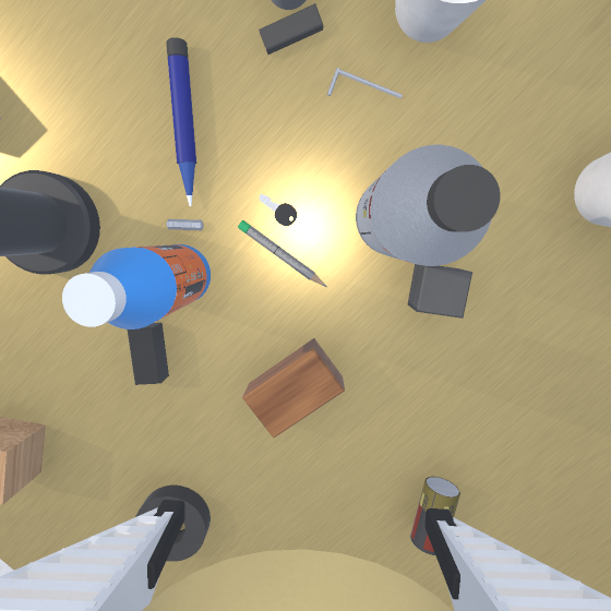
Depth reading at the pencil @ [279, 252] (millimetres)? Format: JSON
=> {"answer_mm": 372}
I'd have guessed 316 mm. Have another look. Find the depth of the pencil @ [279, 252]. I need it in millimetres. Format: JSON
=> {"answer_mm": 372}
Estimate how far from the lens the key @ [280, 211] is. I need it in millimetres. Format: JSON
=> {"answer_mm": 371}
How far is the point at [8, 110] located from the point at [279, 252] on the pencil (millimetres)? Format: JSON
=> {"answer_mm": 270}
